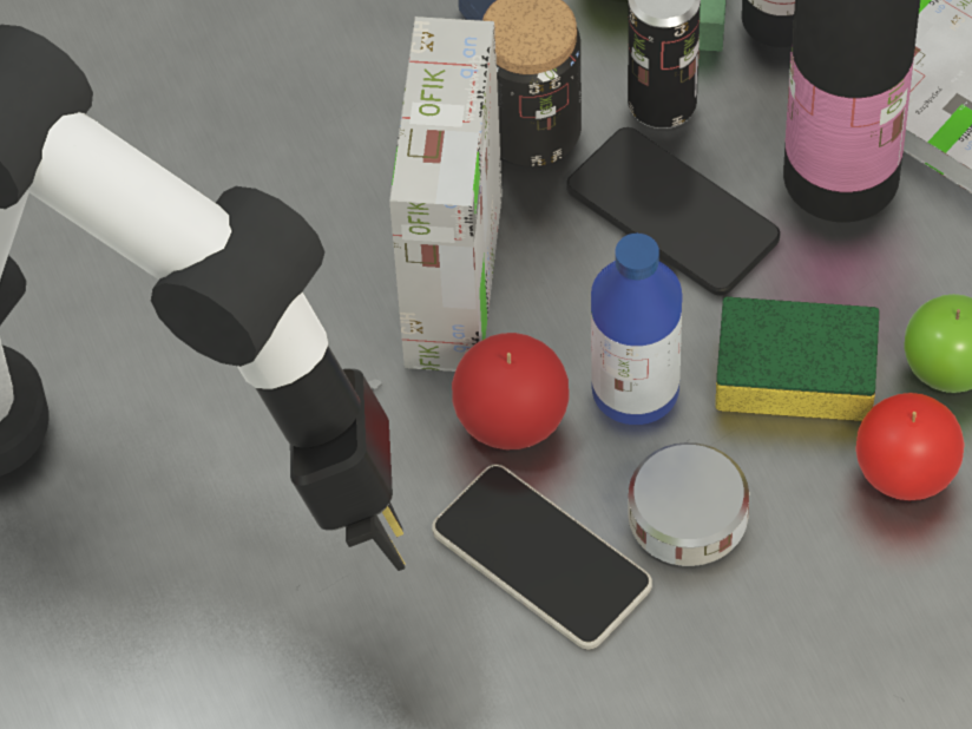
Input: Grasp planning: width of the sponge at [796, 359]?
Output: About 0.4 feet.
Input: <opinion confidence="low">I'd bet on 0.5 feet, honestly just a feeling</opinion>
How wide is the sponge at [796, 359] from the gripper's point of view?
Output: About 0.4 feet.
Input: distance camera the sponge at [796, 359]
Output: About 8.4 feet.
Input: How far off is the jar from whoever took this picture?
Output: About 8.6 feet.
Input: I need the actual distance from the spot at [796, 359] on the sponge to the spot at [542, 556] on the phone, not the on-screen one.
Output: About 0.8 feet.
